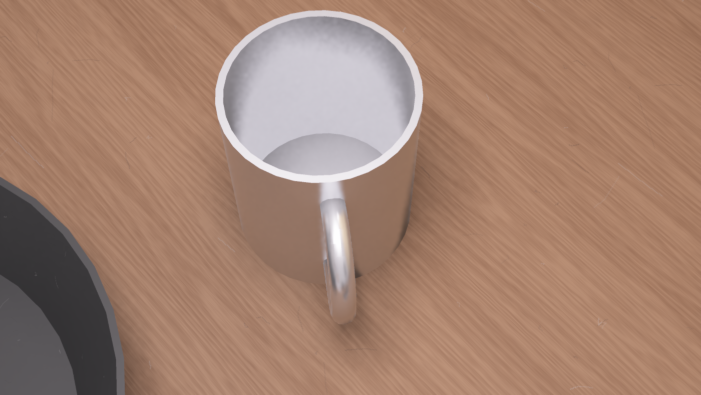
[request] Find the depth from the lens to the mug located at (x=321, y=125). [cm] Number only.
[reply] 47.3
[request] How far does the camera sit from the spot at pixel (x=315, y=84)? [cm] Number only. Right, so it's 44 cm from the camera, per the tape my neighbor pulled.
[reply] 44
